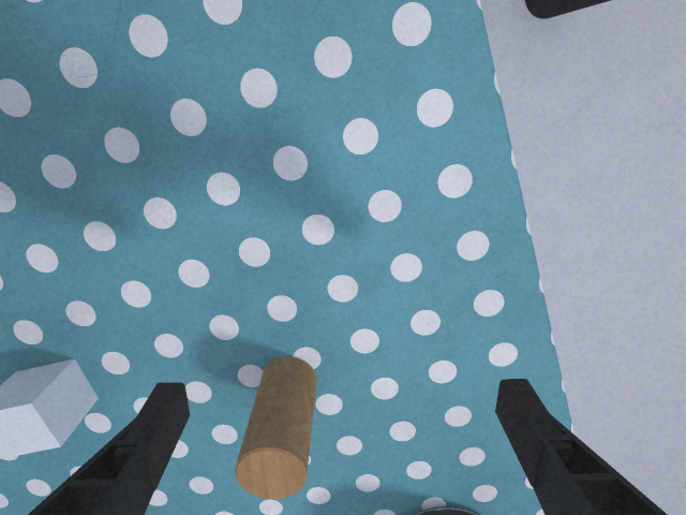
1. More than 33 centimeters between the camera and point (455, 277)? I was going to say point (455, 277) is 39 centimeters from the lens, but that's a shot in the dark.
No
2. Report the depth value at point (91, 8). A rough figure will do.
18 centimeters
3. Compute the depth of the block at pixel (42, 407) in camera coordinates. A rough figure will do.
22 centimeters
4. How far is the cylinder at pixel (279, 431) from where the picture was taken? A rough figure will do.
19 centimeters
